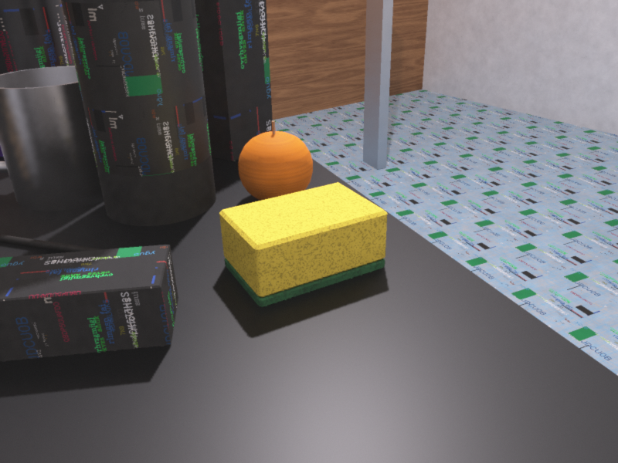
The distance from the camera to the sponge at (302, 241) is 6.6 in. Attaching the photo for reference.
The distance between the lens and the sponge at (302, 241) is 6.6 in.
